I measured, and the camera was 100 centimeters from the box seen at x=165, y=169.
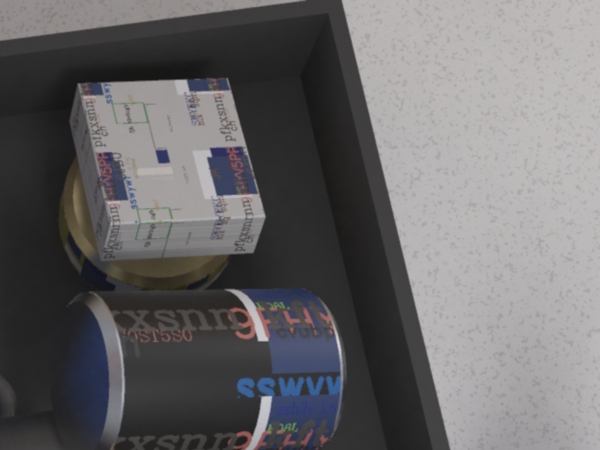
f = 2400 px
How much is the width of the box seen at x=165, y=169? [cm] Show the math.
Depth = 100.0 cm (your figure)
Edge pixels: (81, 172), (250, 163)
Apparent span = sqrt((250 - 81)**2 + (172 - 163)**2) = 169 px
Actual span = depth * apparent span / focal length = 100.0 * 169 / 2400 = 7.0 cm
